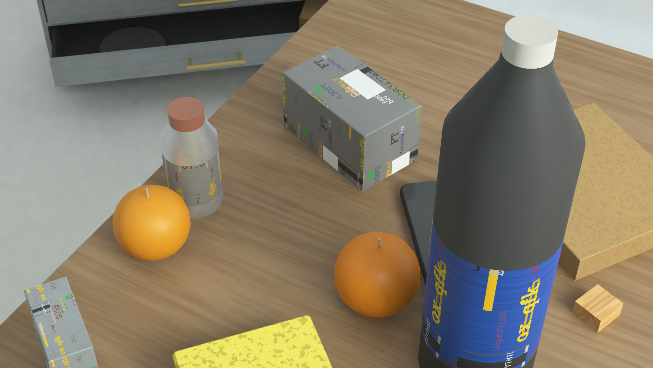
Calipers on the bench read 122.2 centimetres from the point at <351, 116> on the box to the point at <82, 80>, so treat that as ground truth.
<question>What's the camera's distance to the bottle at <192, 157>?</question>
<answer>around 67.3 centimetres</answer>
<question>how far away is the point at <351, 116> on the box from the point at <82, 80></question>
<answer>122.2 centimetres</answer>
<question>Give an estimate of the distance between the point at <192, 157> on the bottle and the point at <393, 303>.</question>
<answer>around 16.4 centimetres</answer>
